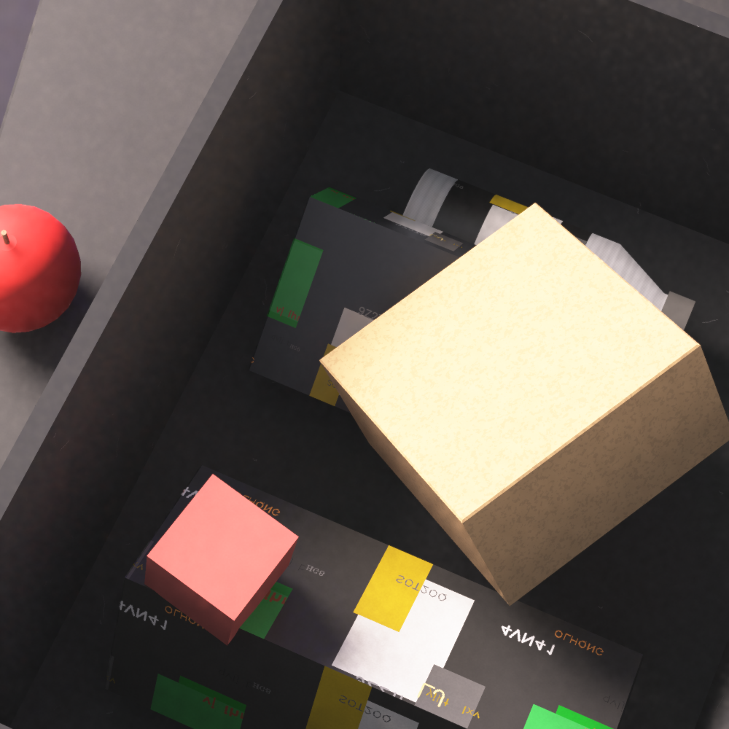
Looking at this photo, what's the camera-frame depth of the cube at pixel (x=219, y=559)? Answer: 29 inches
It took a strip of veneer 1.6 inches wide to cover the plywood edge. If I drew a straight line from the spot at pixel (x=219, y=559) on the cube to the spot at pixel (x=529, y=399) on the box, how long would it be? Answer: 5 inches
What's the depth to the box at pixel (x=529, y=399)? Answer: 29 inches
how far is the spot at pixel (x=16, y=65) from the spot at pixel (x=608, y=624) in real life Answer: 48 inches
